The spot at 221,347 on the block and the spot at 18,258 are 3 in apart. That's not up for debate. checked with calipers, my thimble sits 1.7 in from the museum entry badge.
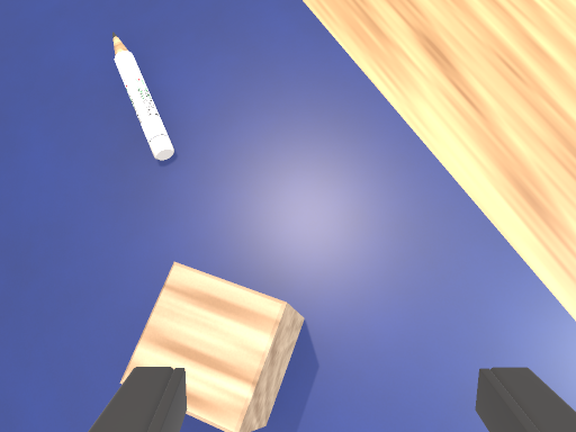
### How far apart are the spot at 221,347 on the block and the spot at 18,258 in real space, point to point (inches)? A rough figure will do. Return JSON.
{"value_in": 3}

